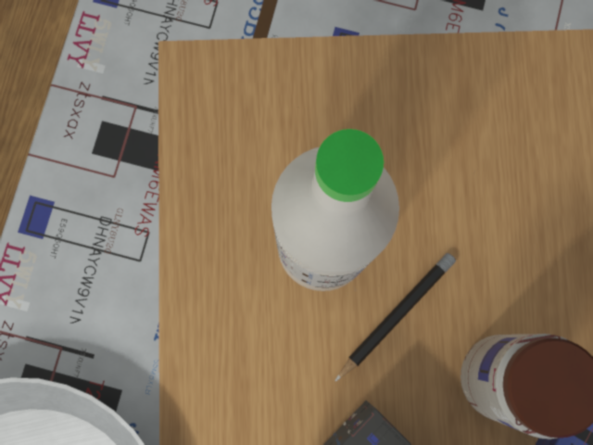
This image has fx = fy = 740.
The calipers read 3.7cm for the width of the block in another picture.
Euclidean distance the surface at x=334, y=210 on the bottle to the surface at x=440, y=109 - 30.9cm
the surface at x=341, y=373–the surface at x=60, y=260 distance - 25.2cm
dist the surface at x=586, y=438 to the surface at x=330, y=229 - 30.6cm
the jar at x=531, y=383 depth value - 48cm
